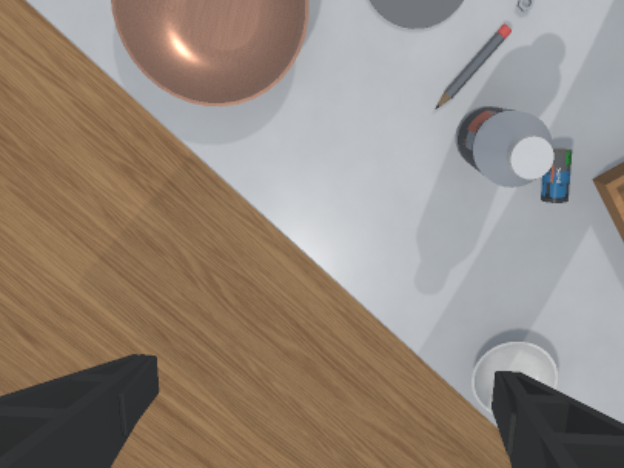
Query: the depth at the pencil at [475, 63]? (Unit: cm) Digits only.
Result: 47.8
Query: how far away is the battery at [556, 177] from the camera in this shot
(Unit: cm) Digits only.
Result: 48.3
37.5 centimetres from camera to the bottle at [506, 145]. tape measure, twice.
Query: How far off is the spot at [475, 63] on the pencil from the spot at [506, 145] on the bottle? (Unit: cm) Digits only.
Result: 14
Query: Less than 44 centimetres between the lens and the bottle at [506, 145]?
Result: Yes.
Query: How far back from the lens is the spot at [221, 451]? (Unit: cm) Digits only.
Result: 157
